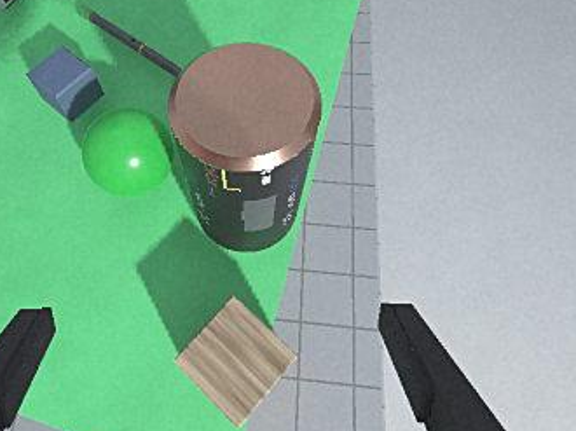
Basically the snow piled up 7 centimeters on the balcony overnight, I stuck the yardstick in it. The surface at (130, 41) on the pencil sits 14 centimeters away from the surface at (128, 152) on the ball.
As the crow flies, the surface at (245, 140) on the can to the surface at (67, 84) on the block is 19 centimeters.
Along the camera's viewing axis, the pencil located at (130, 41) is 36 centimeters out.
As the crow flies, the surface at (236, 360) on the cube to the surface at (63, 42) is 30 centimeters.
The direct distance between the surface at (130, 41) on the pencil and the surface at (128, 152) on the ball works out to 14 centimeters.
